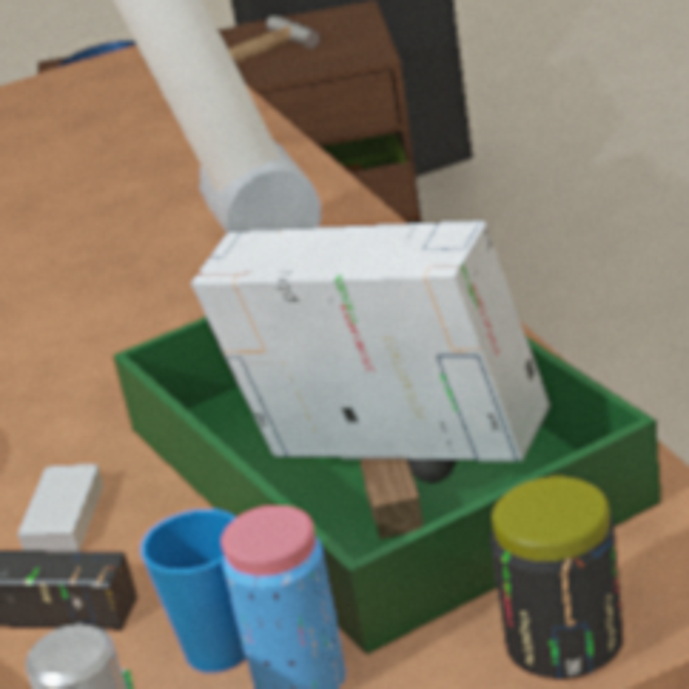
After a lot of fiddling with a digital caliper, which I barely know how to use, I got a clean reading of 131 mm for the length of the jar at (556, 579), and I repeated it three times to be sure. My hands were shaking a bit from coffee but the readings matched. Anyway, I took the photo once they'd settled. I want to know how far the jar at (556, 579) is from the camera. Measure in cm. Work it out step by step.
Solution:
Real size = 13.1 cm (given)
Endpoints: (545, 478), (571, 679)
Size in the image = sqrt((571 - 545)^2 + (679 - 478)^2) = 203 px
Focal length ≈ 1850 px
Depth = focal length * real size / size in the image = 1850 * 13.1 / 203 = 119.4 cm
